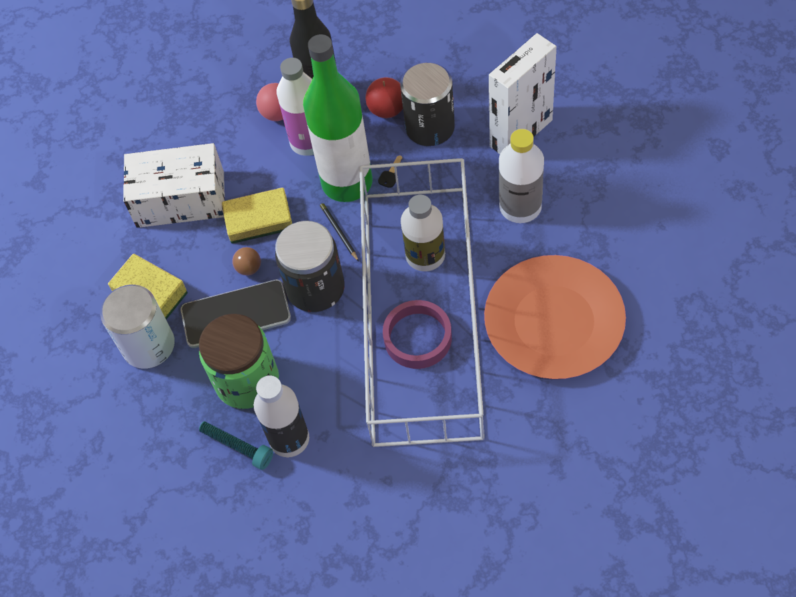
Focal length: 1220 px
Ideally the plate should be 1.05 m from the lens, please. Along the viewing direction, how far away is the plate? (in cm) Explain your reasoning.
True span: about 18.7 cm
Endpoints: (484, 317), (625, 317)
Span in pixels = 625 - 484 = 141 px
Depth = focal length * true span / span in pixels = 1220 * 18.7 / 141 = 161.8 cm
